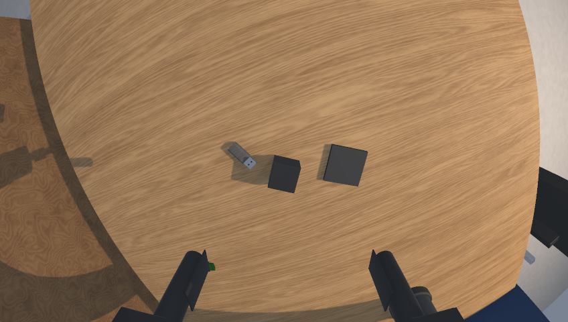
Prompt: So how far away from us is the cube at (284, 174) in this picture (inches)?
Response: 11.4in

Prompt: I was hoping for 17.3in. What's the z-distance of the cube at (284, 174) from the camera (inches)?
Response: 11.4in

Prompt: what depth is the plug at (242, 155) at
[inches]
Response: 12.1in

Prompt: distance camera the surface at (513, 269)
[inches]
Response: 16in

